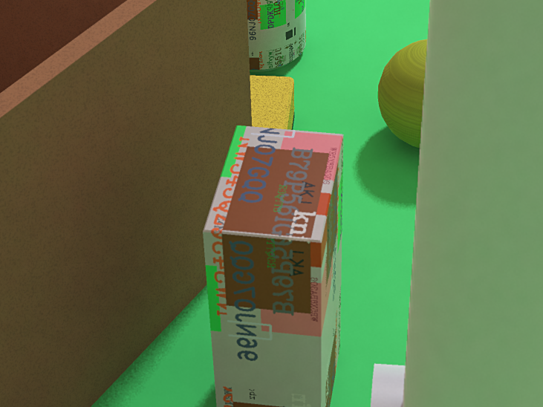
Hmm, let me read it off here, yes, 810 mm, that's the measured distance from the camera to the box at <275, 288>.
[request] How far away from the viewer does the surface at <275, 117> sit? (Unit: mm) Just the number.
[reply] 1160
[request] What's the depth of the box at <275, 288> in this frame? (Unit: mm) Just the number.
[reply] 810
